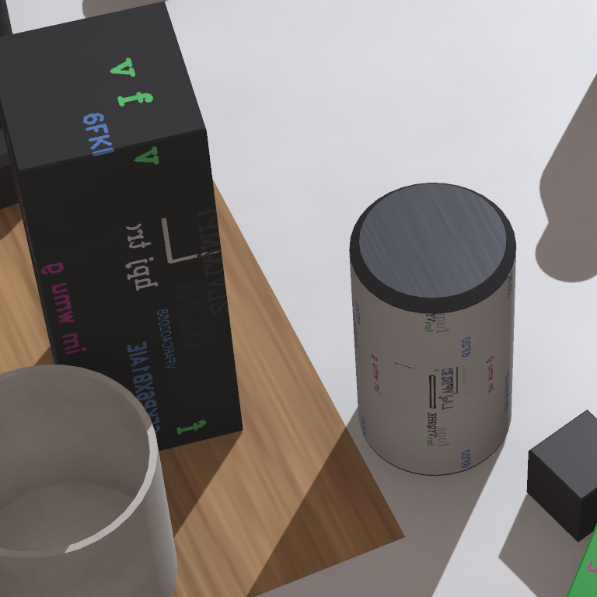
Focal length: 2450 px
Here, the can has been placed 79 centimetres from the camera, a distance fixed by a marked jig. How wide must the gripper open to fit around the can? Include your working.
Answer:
Depth ≈ 79.0 cm (as stated)
Opposite edges: (354, 329), (513, 329)
Apparent size = 513 - 354 = 159 px
Physical size = depth * apparent size / focal length = 79.0 * 159 / 2450 = 5.1 cm
